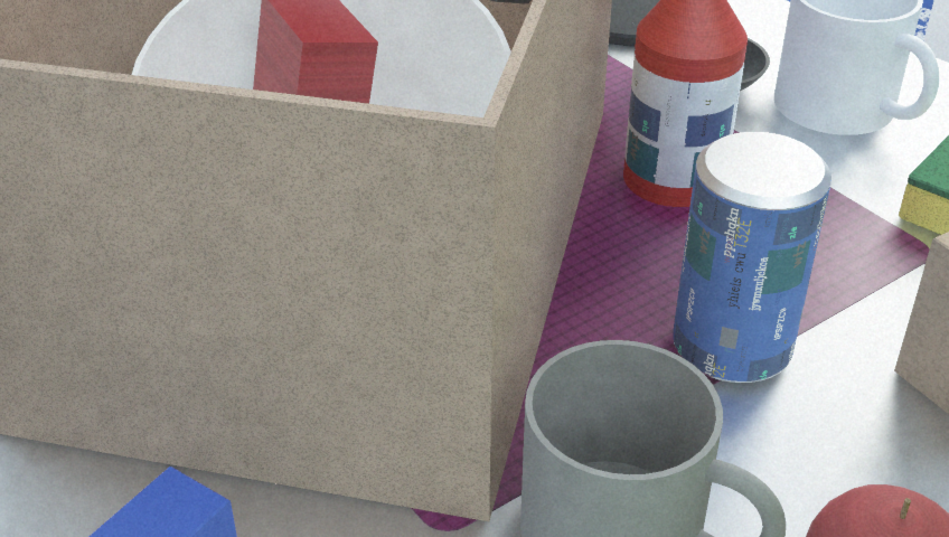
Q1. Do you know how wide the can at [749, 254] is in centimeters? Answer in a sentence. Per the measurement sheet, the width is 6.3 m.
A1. It looks closer to 6.3 centimeters, so I'd double-check that 6.3 m.

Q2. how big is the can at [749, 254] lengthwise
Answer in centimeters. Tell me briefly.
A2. Roughly 13.2 centimeters.

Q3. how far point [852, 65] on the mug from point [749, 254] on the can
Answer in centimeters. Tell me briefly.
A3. Roughly 28.2 centimeters in a straight line.

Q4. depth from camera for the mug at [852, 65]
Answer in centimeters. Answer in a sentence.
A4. That's 82.3 centimeters.

